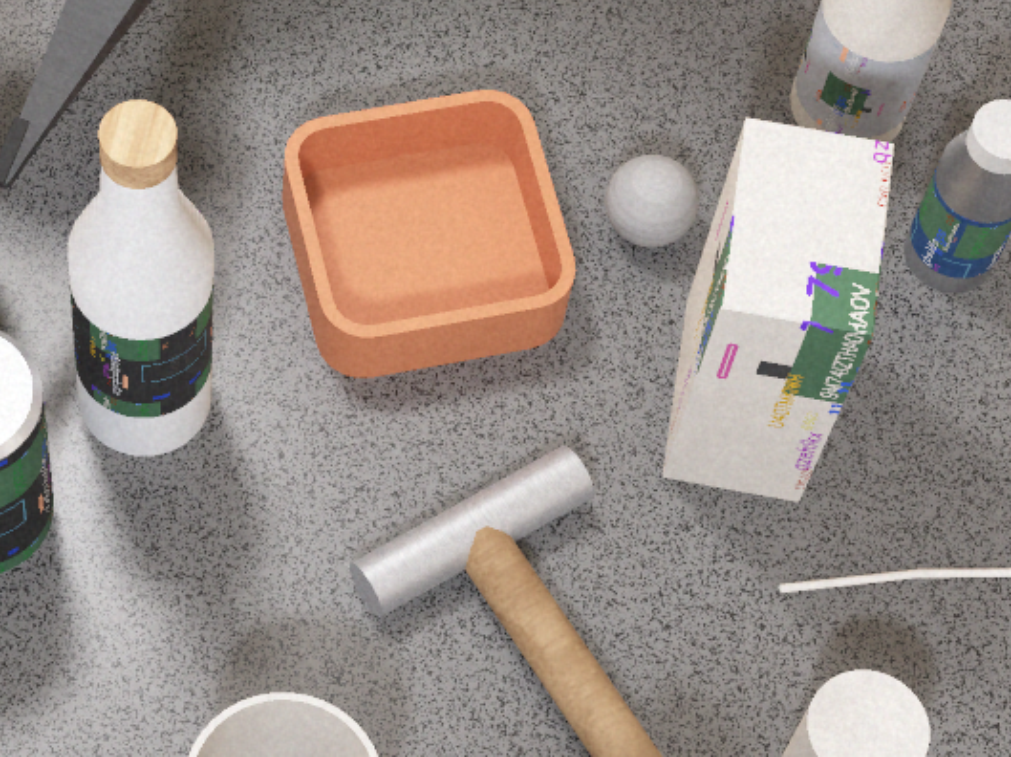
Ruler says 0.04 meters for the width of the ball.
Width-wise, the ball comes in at 0.04 meters.
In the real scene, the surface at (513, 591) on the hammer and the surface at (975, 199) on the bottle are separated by 0.26 meters, point to point.
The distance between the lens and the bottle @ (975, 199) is 1.27 meters.
